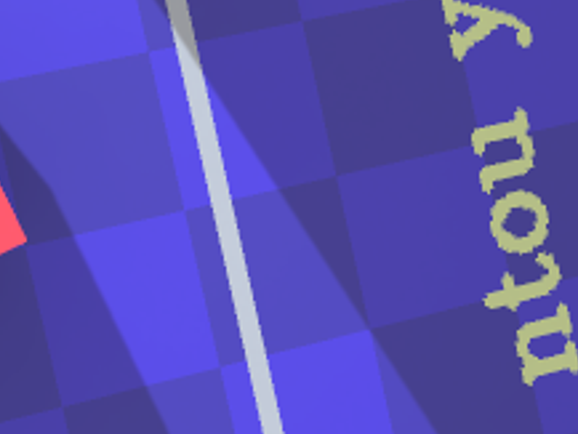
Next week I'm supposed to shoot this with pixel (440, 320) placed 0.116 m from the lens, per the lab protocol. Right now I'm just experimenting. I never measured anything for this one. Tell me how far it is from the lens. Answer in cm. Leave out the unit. 14.2
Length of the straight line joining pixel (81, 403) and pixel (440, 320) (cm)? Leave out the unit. 3.7
